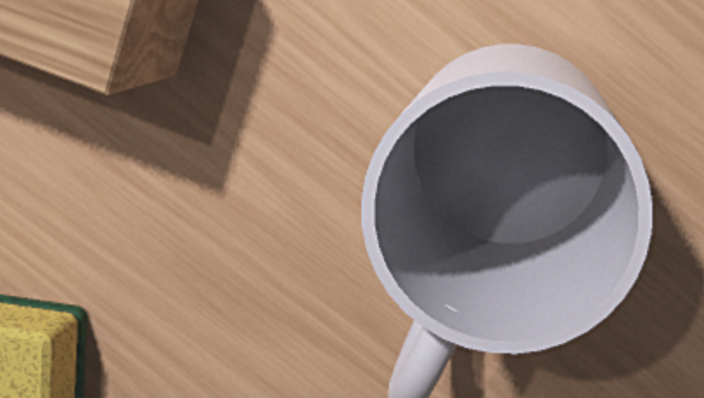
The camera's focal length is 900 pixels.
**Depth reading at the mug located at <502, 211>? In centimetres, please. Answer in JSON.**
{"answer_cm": 28.1}

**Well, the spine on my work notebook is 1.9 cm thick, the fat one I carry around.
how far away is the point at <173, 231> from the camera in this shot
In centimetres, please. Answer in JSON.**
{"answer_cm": 30.8}

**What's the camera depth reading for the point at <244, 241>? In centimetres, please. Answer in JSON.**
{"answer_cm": 30.4}

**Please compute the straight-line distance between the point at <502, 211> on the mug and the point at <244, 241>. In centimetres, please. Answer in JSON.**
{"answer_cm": 8.6}

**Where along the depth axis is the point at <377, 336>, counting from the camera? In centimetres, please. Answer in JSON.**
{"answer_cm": 30.4}

